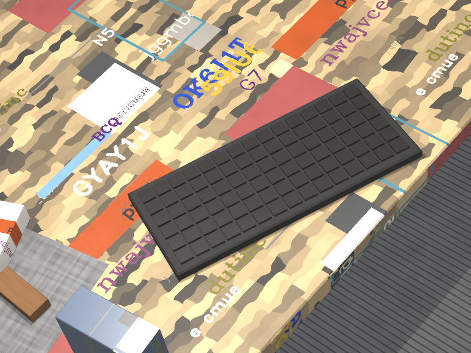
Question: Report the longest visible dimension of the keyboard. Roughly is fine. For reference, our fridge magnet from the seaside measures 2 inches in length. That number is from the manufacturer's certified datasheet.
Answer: 12 inches

